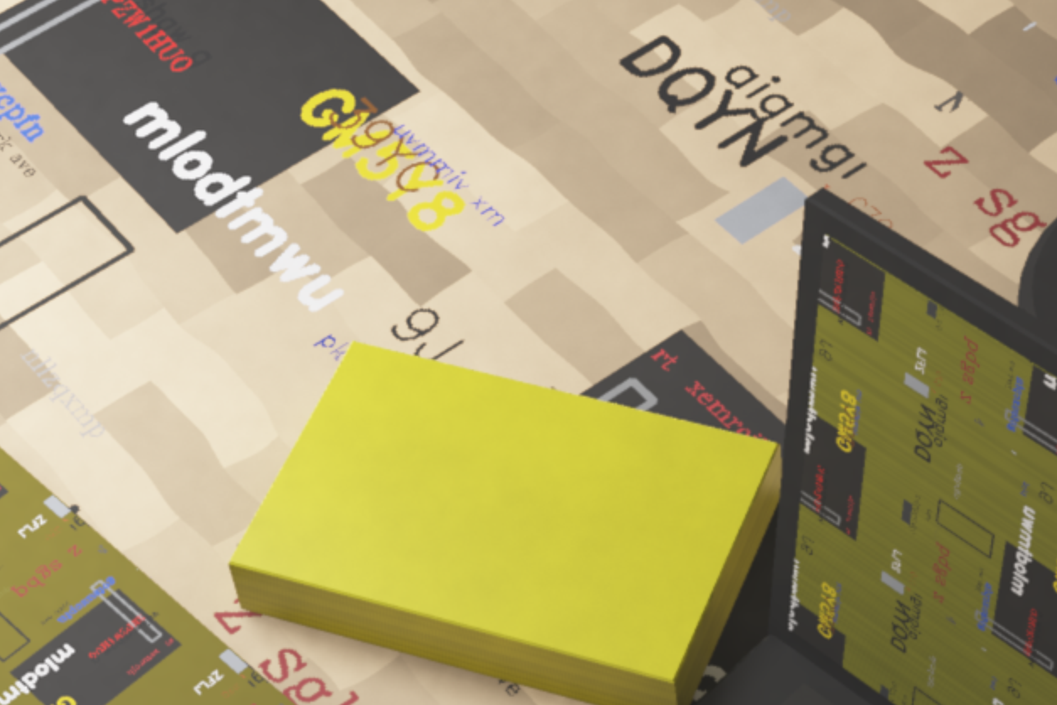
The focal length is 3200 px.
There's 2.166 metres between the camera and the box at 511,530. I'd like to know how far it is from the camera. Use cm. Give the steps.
Distance = 216.6 cm (given)
So the depth is 216.6 cm.
